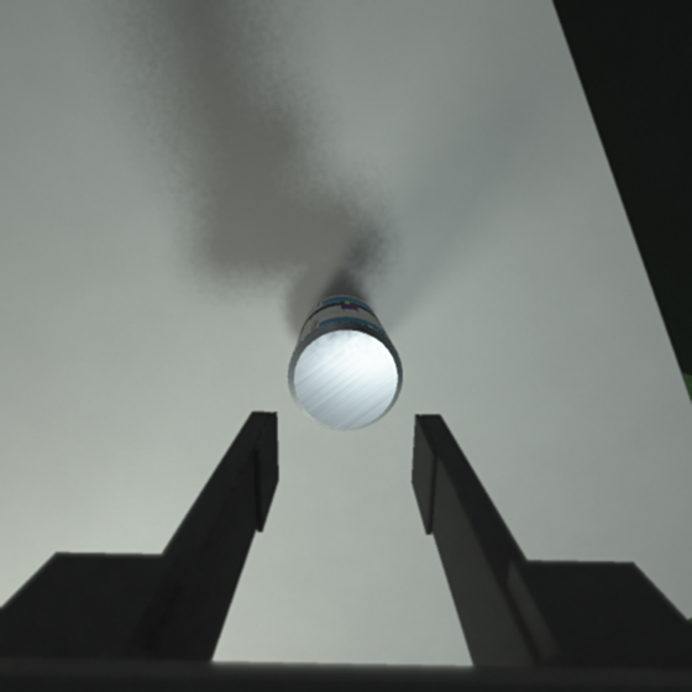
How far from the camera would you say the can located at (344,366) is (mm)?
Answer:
216 millimeters
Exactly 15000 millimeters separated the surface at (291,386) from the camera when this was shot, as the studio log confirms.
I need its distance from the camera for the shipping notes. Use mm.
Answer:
It looks closer to 221 millimeters, so I'd double-check that 15000 millimeters.
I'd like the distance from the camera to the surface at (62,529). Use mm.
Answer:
378 millimeters
